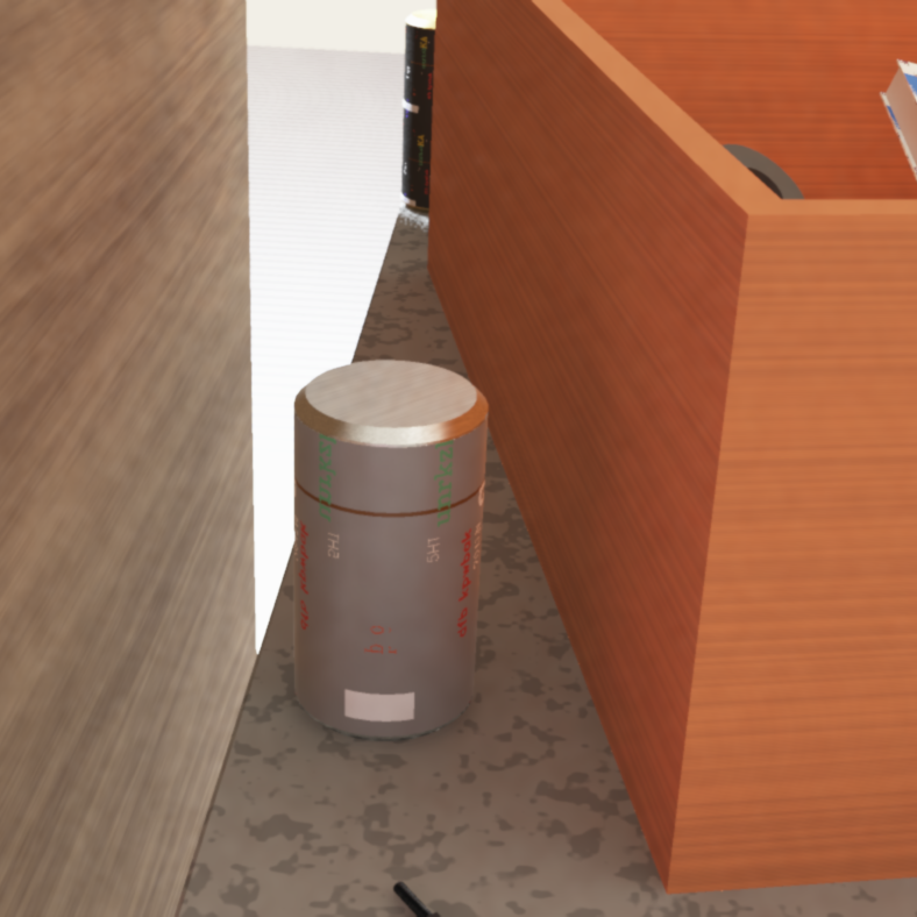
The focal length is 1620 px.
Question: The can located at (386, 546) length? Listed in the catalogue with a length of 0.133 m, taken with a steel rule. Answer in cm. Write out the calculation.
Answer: Real span ≈ 13.3 cm (given)
Answer: 13.3 cm
